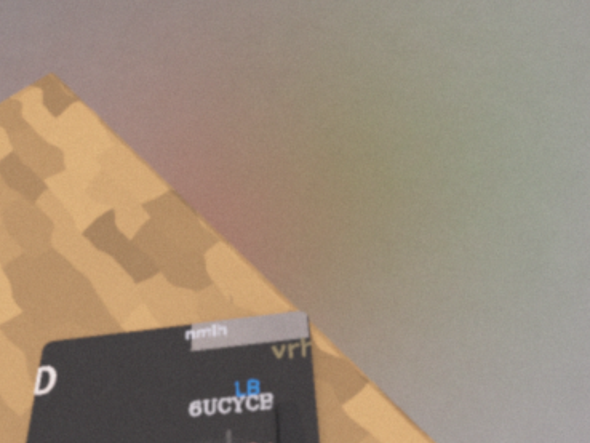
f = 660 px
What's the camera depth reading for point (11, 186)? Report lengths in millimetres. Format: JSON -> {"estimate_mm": 257}
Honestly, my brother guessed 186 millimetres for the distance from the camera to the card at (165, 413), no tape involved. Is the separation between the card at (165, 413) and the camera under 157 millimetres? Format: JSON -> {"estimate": false}
